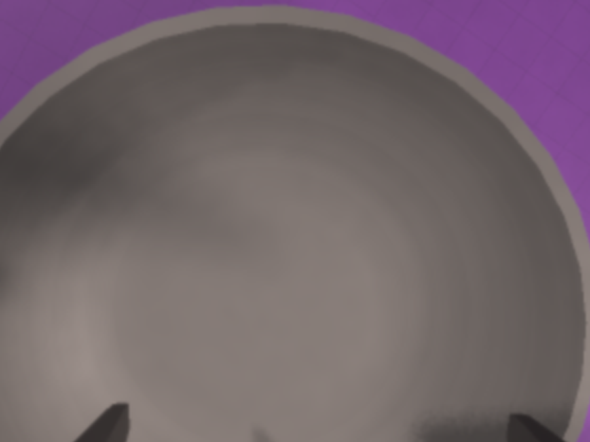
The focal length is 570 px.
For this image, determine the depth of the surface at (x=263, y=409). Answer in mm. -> 144 millimeters
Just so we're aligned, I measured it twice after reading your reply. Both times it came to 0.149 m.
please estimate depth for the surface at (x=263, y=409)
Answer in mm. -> 149 millimeters
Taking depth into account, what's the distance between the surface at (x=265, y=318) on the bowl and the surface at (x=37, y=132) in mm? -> 70 millimeters
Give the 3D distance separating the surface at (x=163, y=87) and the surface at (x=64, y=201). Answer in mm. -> 35 millimeters
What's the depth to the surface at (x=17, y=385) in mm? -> 127 millimeters
